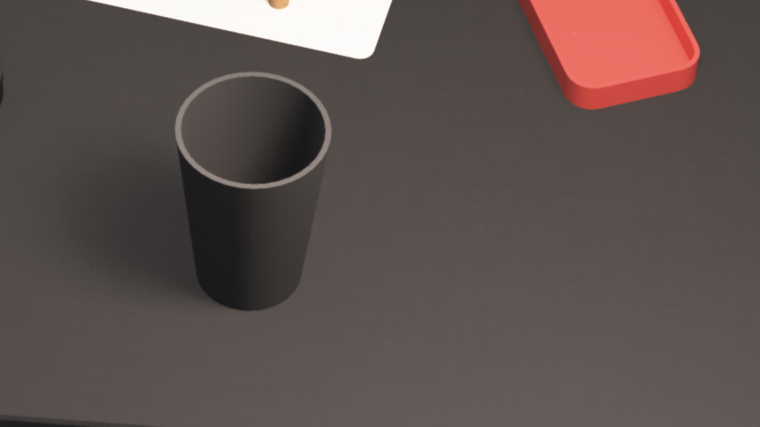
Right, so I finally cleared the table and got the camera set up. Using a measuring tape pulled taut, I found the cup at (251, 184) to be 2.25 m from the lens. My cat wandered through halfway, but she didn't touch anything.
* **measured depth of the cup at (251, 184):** 2.25 m
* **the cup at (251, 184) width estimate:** 0.07 m
